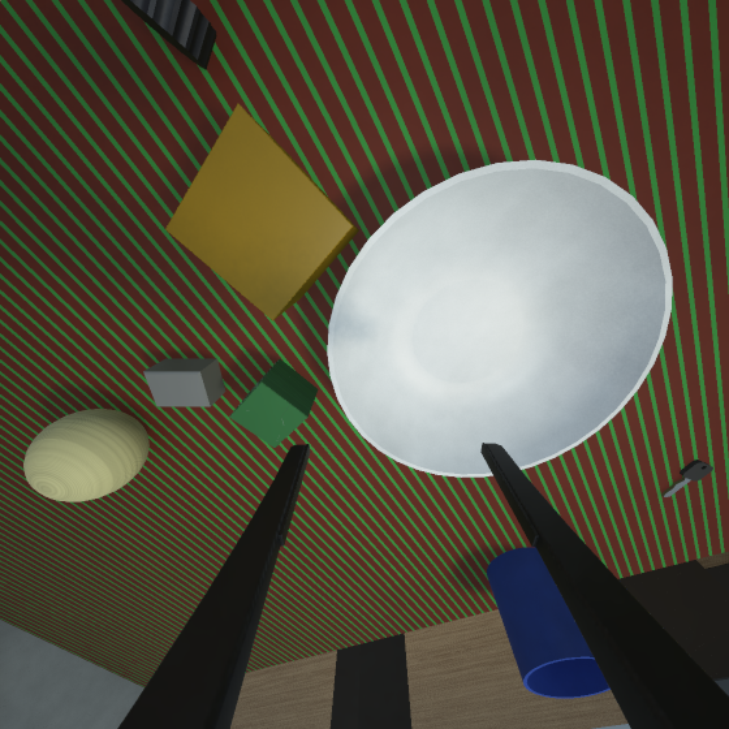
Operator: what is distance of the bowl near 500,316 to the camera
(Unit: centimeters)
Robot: 18.4
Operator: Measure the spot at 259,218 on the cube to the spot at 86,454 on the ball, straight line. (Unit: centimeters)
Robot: 19.9
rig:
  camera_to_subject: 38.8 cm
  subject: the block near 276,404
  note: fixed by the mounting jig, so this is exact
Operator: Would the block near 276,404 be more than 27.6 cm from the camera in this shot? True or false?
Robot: true
